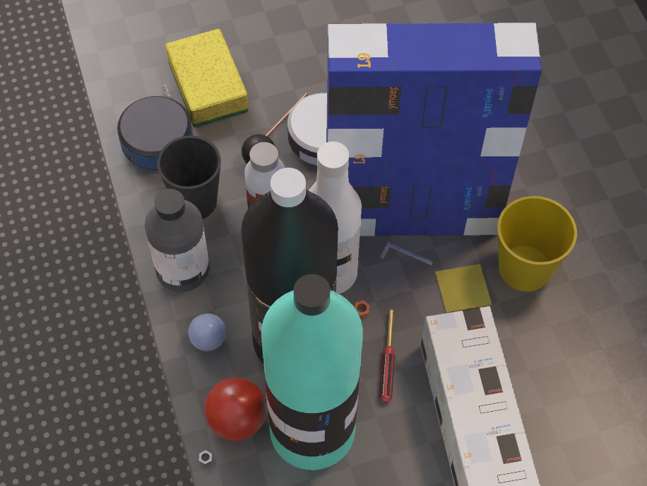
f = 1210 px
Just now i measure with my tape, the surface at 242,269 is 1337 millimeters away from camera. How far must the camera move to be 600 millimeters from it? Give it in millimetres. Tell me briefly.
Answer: It works out to 737 millimeters.
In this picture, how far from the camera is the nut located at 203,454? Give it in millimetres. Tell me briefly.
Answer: That's 1227 millimeters.
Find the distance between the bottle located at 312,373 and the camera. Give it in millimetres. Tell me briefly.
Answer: 1018 millimeters.
